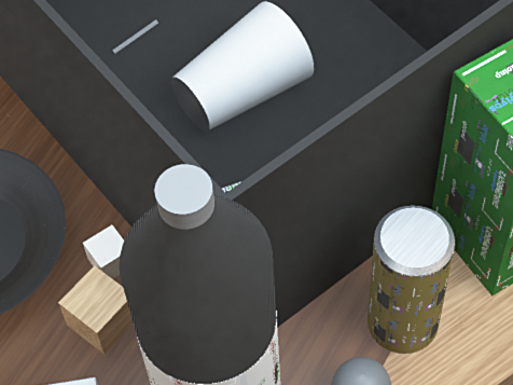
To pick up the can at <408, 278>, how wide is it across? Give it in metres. About 0.051 meters
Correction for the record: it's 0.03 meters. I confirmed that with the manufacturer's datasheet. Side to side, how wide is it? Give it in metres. 0.03 meters
